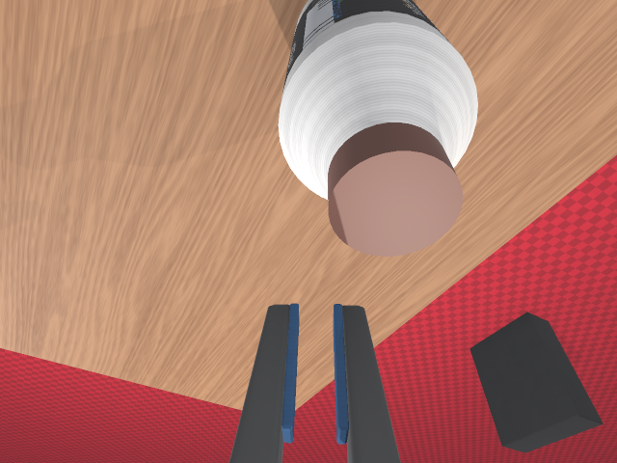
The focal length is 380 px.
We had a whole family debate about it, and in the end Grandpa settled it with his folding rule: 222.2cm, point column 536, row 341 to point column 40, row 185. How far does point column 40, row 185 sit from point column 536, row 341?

222.2cm

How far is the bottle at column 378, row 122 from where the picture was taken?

about 10.7cm

